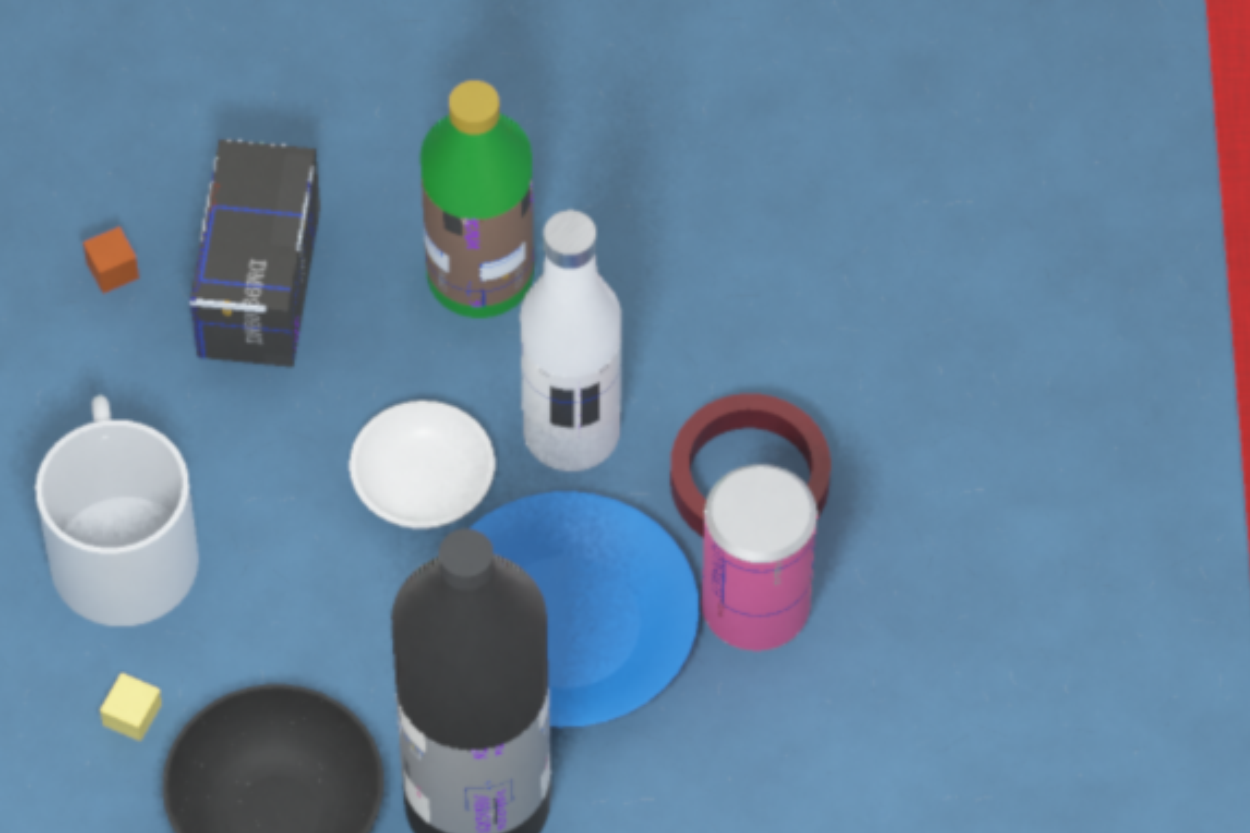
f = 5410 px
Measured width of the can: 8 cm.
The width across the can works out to 8 cm.
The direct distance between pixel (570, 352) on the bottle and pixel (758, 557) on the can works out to 21 cm.
